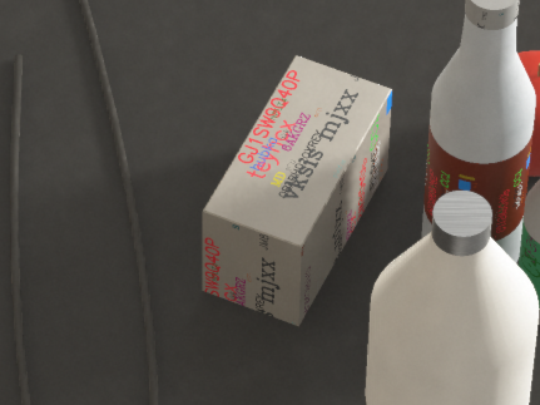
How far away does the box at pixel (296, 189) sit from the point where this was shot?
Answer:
approx. 2.29 metres
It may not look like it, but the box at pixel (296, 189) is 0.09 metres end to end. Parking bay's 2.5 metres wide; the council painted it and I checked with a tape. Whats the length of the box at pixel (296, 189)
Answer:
0.09 metres
